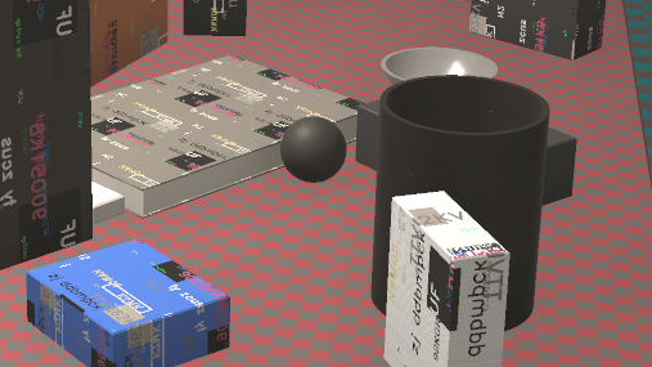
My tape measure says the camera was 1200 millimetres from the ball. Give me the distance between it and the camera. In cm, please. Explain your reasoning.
Depth ≈ 120.0 cm (given)
Answer: 120.0 cm
